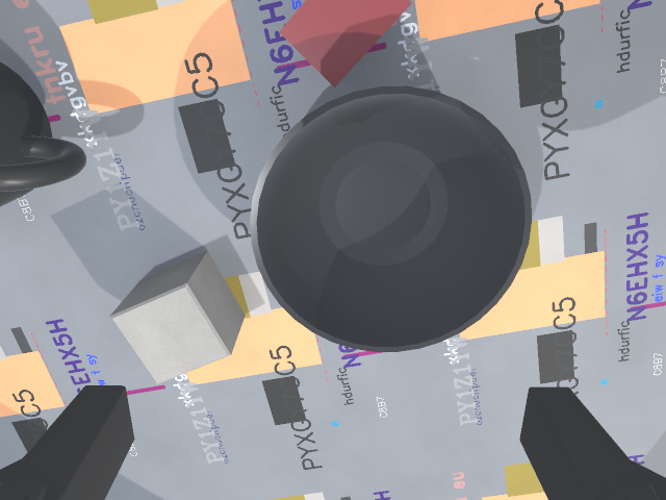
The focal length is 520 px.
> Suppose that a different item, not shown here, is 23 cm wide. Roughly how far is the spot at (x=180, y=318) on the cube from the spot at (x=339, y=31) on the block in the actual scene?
about 15.1 cm
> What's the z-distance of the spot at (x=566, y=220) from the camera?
about 27.7 cm
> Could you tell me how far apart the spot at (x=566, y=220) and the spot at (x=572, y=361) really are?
about 9 cm
